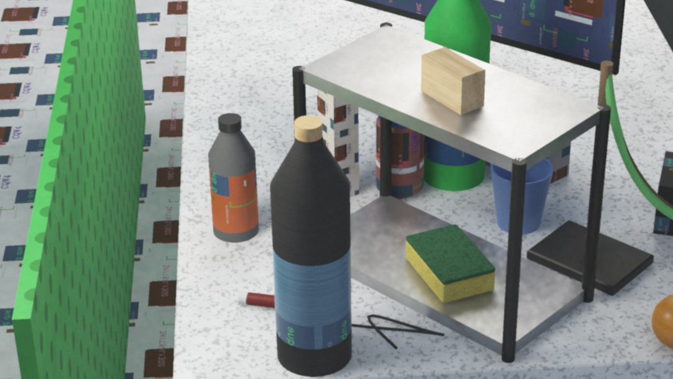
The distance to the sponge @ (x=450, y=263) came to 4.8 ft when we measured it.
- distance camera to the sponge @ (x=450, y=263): 4.8 ft.
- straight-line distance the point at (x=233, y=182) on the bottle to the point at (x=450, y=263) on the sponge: 0.8 ft.
